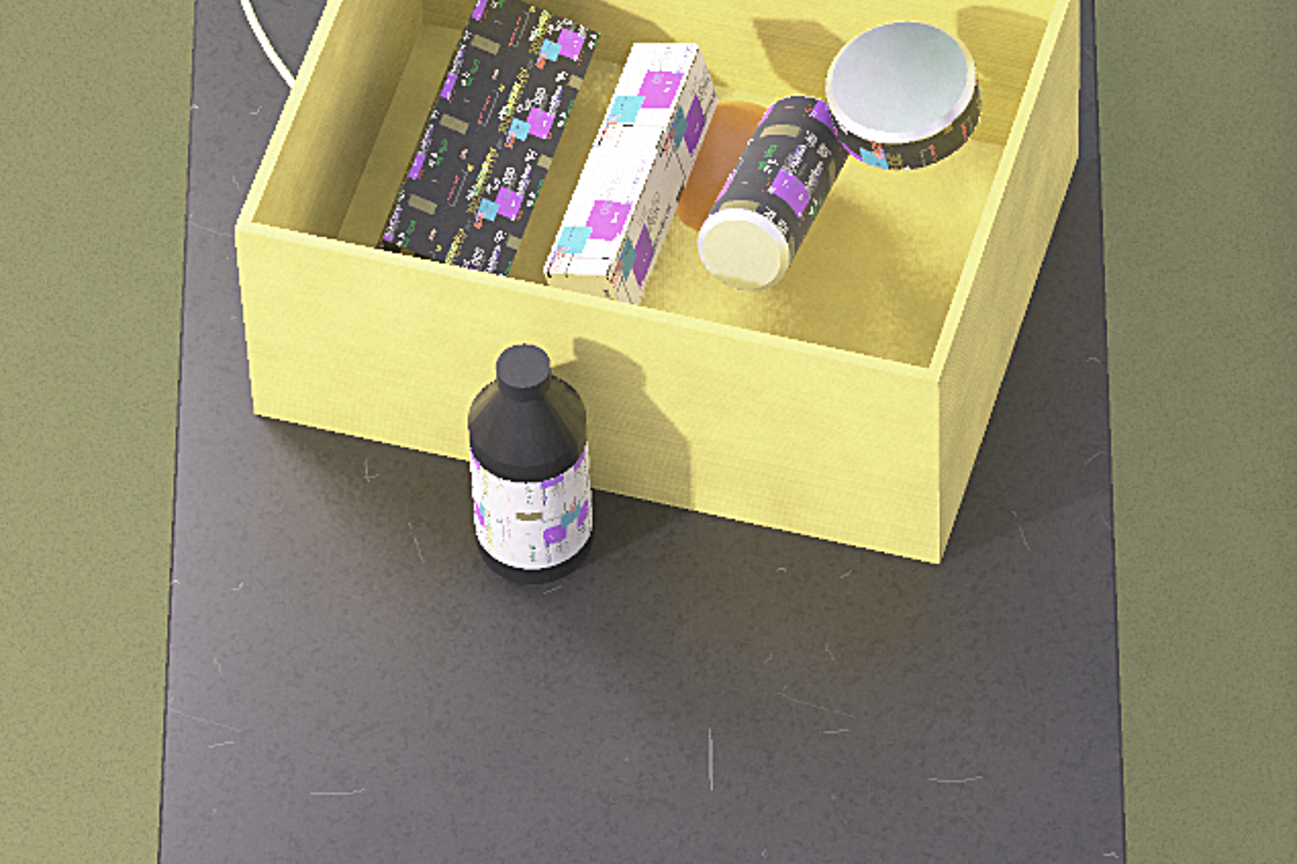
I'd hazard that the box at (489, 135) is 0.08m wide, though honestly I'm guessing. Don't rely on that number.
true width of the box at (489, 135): 0.07m
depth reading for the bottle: 4.92m
